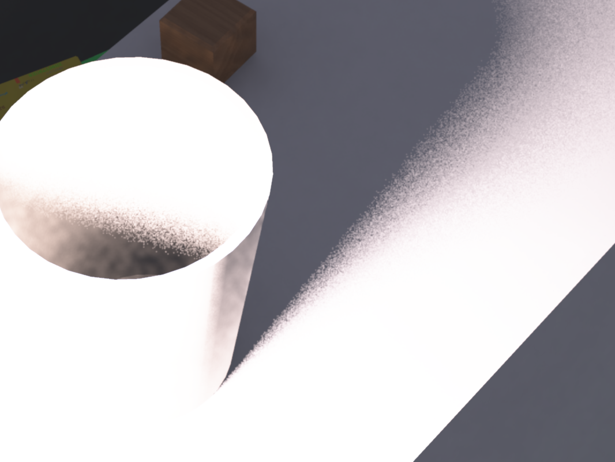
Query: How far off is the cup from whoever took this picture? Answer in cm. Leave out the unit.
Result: 54.5
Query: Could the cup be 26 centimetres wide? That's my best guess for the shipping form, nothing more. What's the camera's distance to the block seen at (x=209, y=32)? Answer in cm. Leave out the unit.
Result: 59.9
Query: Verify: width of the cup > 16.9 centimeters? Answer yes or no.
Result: no
